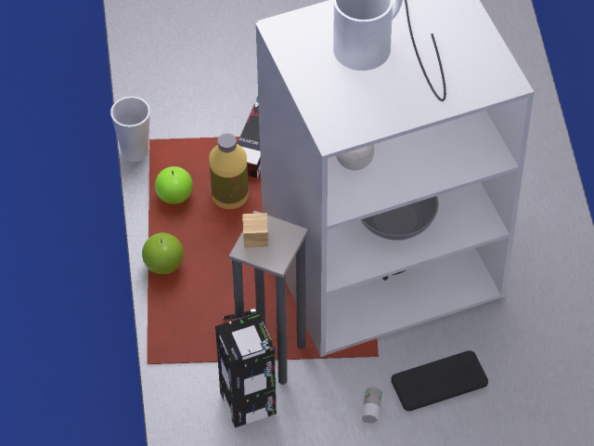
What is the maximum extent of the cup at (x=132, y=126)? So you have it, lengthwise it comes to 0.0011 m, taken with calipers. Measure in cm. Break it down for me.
0.0011 m can't be right, so I'll go by the picture.
Depth ≈ 327.7 cm
Opposite edges: (130, 97), (130, 161)
Size in pixels = 161 - 97 = 64 px
Focal length ≈ 1950 px
True size = depth · size in pixels / focal length = 327.7 · 64 / 1950 = 10.8 cm
